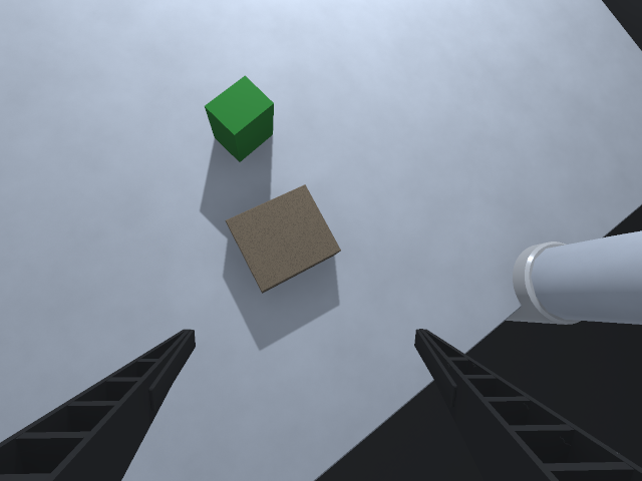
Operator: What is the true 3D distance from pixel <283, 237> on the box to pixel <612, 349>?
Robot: 166 cm
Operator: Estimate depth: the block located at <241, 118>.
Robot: 27.6 cm
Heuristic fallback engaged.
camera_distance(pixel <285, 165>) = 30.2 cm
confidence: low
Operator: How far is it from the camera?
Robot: 33.2 cm
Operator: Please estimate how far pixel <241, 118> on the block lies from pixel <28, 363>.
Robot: 27.3 cm
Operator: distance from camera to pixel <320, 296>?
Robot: 31.1 cm
